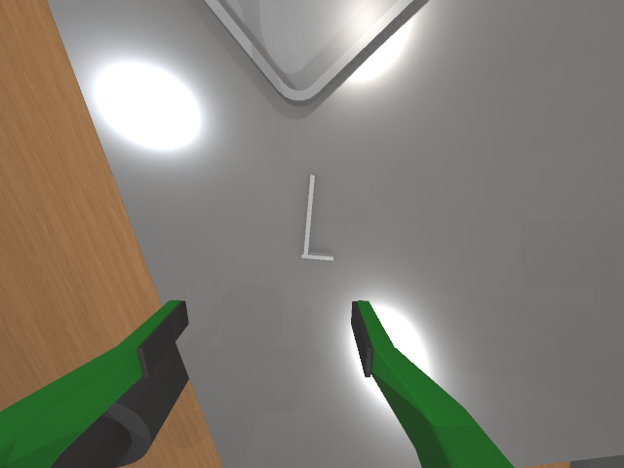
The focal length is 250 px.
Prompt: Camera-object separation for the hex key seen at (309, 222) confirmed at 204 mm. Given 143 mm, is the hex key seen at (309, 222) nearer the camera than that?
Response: No

